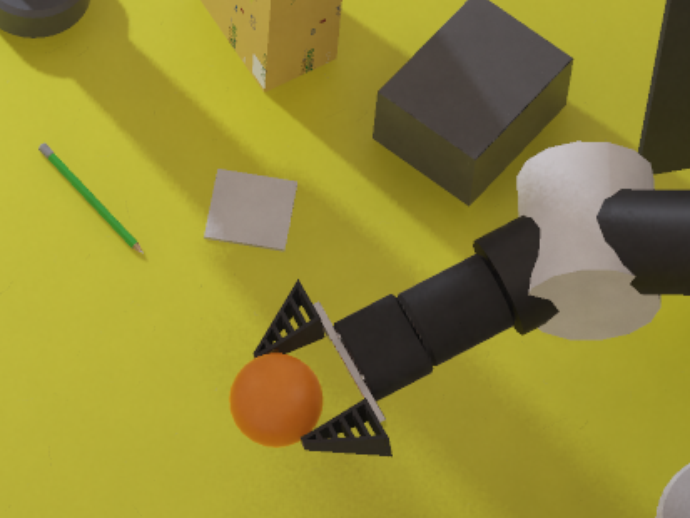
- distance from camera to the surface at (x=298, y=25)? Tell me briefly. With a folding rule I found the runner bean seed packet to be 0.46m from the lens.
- 3.86m.
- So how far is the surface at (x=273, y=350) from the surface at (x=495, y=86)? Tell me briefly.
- About 0.39m.
